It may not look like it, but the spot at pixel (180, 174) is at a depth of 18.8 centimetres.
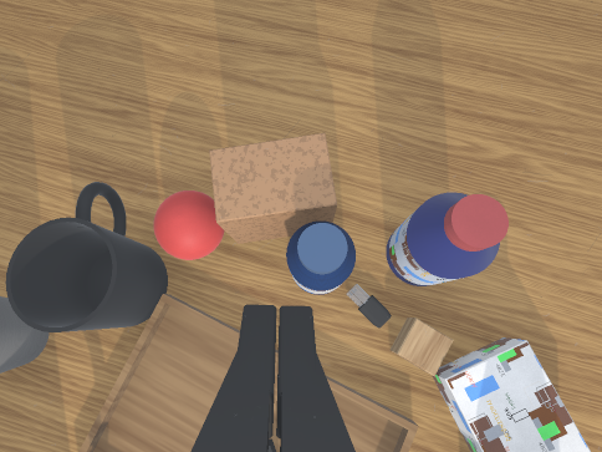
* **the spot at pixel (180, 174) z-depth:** 18.8 centimetres
